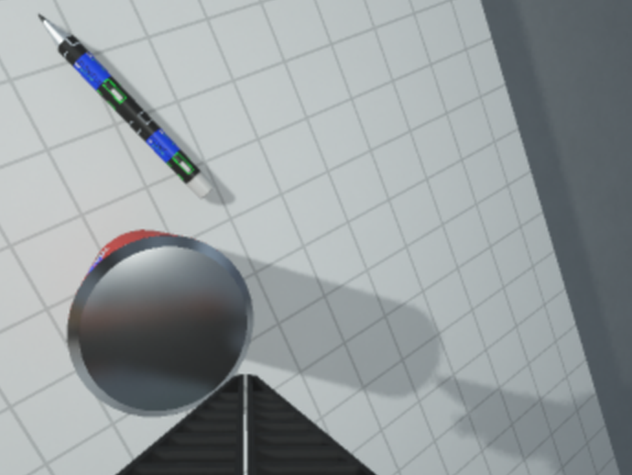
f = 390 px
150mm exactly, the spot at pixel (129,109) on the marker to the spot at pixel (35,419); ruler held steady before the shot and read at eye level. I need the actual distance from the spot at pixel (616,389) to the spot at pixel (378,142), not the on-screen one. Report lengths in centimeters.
187.9
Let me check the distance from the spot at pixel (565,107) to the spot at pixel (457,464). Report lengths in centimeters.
149.6
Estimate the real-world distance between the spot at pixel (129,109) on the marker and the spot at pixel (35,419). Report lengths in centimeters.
15
